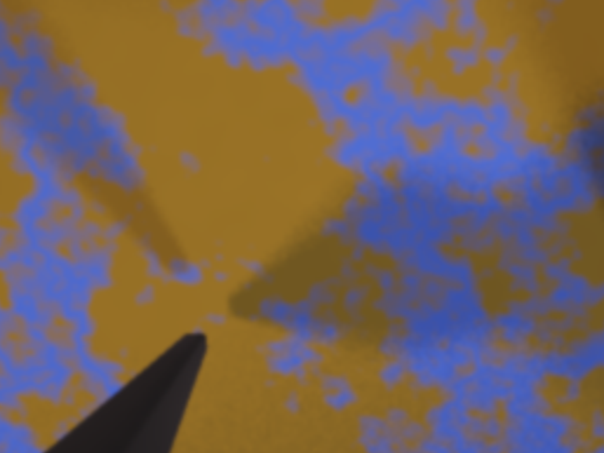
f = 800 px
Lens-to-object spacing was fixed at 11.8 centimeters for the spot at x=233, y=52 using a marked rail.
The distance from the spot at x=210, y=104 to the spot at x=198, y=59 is 0.7 centimeters.
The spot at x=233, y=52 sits 11.8 centimeters from the camera.
